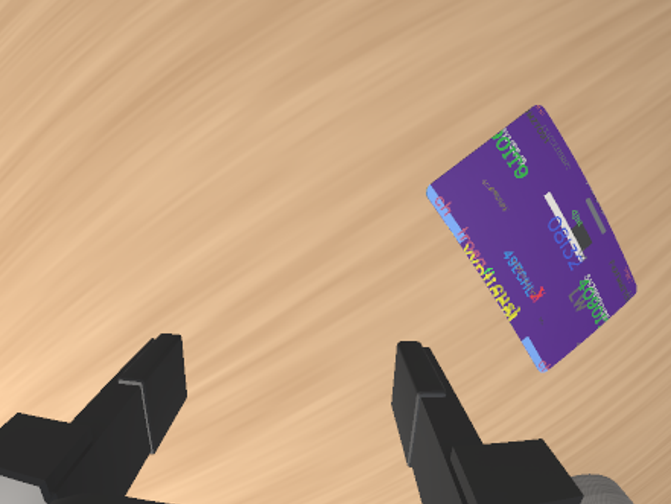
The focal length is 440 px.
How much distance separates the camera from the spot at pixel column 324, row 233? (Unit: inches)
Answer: 5.7
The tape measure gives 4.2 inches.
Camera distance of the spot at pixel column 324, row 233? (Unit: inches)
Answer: 4.2
